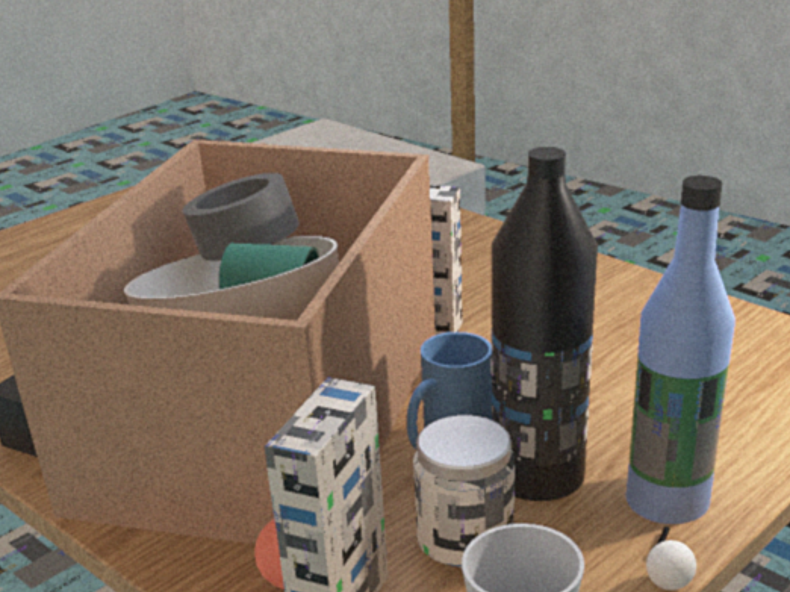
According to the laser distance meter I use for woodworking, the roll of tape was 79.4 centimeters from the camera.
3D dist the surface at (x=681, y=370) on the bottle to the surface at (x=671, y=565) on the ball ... 12 centimeters.
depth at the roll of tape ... 79.4 centimeters.
